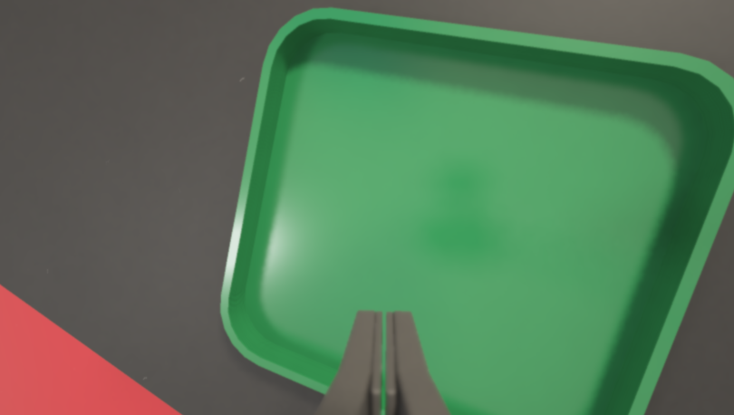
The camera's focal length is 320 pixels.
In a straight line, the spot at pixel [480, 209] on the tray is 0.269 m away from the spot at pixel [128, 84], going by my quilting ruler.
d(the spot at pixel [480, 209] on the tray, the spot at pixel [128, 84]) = 0.269 m
